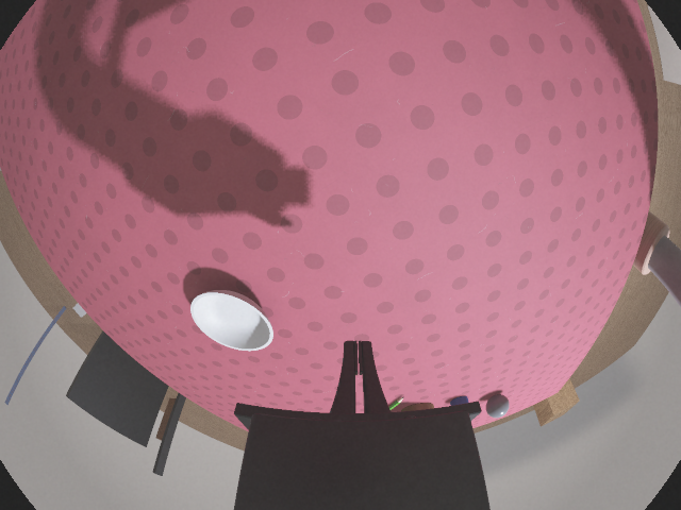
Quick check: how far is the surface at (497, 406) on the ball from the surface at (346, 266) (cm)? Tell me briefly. Around 41cm.
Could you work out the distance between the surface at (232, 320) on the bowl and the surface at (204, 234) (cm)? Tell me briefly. 9.3cm or so.
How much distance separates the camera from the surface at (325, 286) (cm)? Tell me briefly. Approximately 19.4cm.
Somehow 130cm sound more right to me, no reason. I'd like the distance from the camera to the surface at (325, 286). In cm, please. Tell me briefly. I'd say 19.4cm.
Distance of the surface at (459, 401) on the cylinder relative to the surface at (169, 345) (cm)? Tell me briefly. I'd say 45.6cm.
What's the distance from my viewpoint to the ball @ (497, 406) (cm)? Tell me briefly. Its depth is about 32.4cm.
